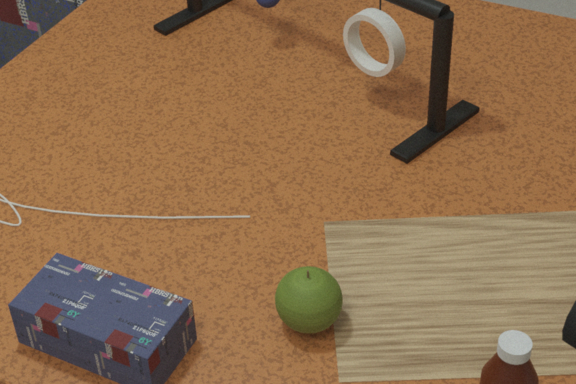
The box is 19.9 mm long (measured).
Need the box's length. 19.9 mm can't be right. It looks like about 19.9 cm.
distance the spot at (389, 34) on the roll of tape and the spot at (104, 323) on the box 56.3 cm
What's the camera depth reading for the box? Its depth is about 112.4 cm.
